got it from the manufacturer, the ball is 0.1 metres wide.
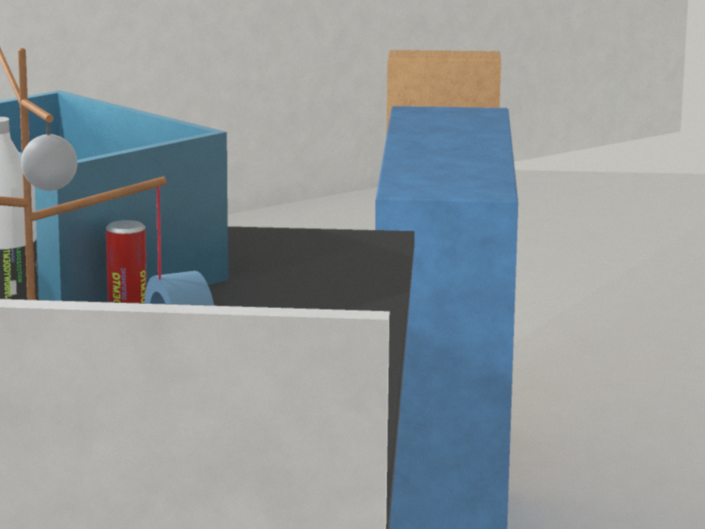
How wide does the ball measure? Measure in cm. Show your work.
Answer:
Actual size = 10.0 cm (from the question)
There's nothing to calculate: the width is 10.0 cm.
